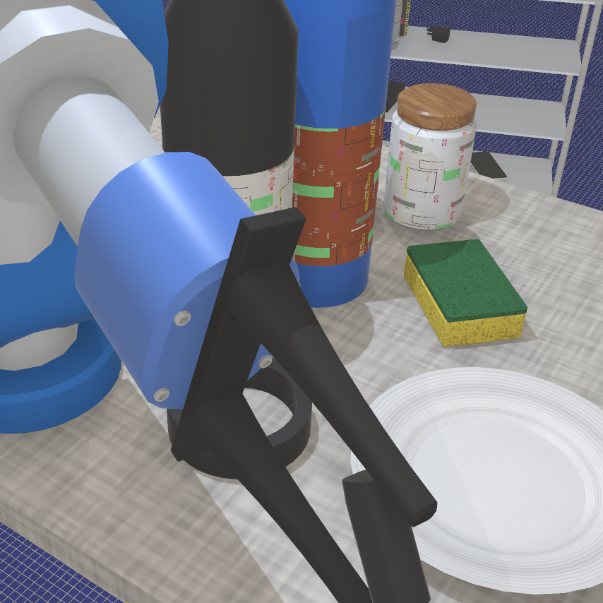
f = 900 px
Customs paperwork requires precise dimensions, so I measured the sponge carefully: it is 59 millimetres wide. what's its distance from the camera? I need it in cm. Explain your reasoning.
Real size = 5.9 cm, as given
Endpoints: (425, 313), (501, 271)
Size in pixels = √((501 − 425)² + (313 − 271)²) = 87 px
Depth = focal length × real size ÷ size in pixels = 900 × 5.9 ÷ 87 = 61.0 cm
